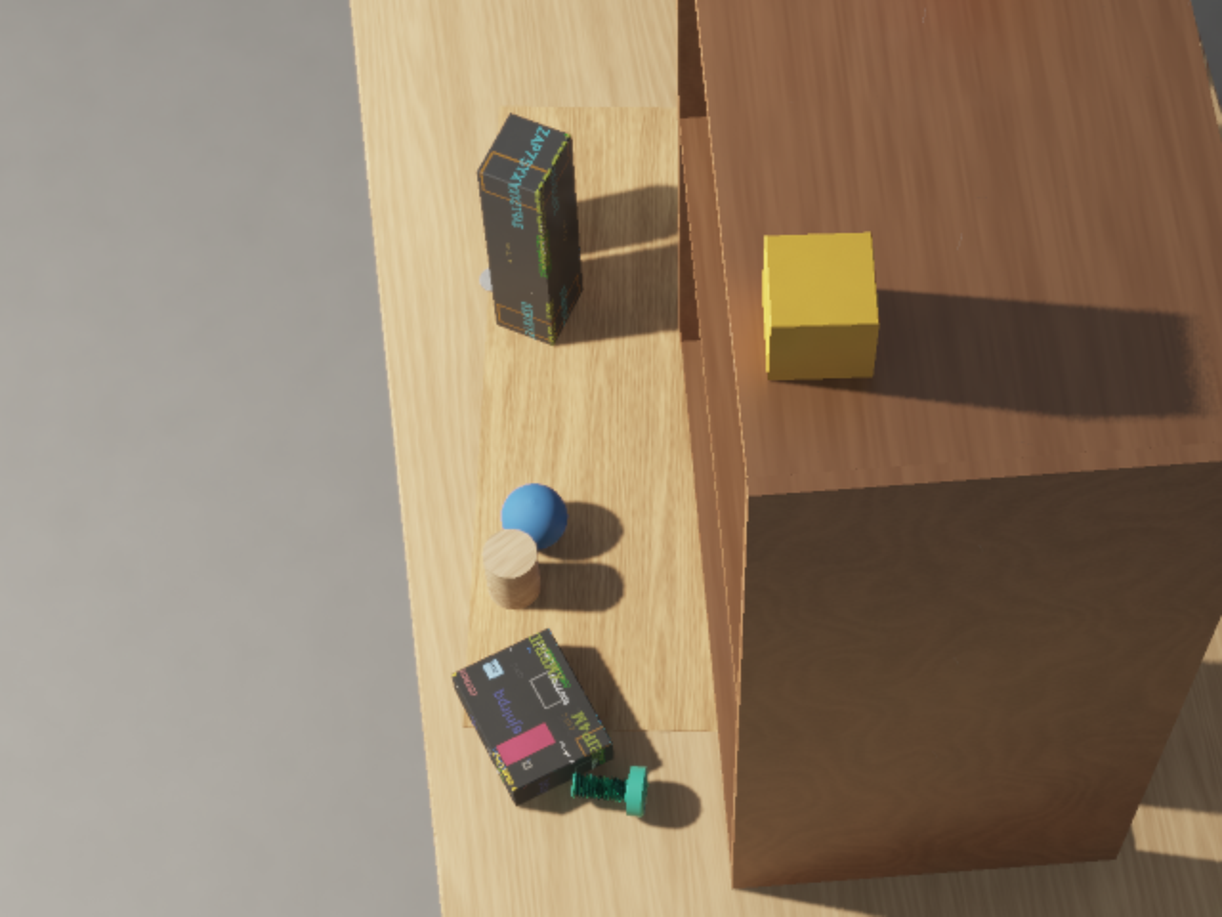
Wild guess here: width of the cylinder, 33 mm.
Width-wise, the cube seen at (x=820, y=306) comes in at 48 mm.
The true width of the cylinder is 32 mm.
